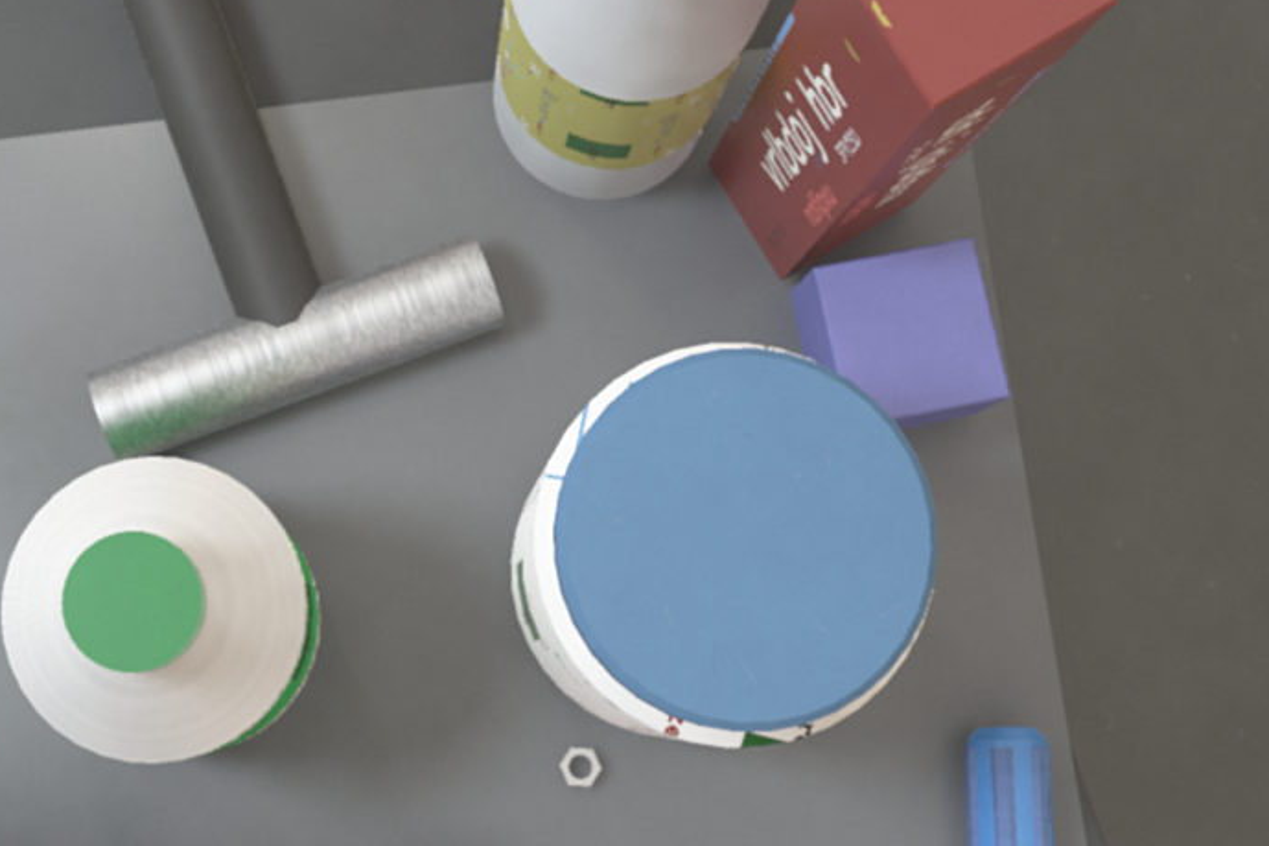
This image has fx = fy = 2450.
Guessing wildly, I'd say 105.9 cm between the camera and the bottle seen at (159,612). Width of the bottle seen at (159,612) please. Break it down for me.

Depth: about 56.0 cm
Opposite edges: (18, 681), (293, 543)
Apparent size = sqrt((293 - 18)^2 + (681 - 543)^2) = 308 px
Actual size = depth * apparent size / focal length = 56.0 * 308 / 2450 = 7.0 cm
